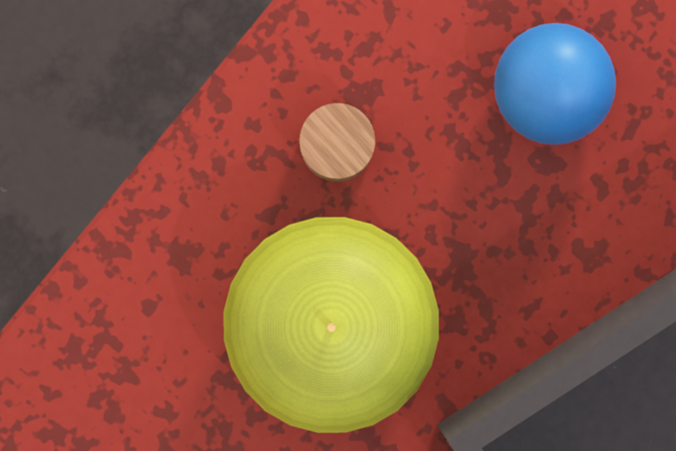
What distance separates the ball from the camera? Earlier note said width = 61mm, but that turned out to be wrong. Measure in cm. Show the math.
Real size ≈ 4.2 cm
Edge pixels: (512, 127), (597, 41)
Size in the image = √((597 - 512)² + (127 - 41)²) = 121 px
Focal length ≈ 2180 px
Distance from the camera = focal length × real size / size in the image = 2180 × 4.2 / 121 = 75.7 cm
